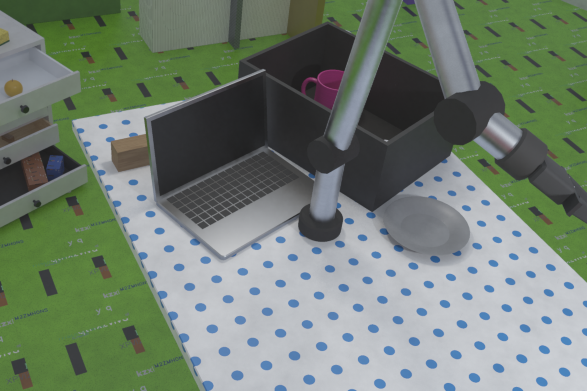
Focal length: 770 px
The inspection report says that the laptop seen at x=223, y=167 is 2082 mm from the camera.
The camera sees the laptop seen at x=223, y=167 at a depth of 2082 mm.
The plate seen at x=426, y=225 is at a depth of 2012 mm.
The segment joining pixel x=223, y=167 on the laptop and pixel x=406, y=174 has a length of 492 mm.
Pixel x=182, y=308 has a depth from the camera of 1711 mm.
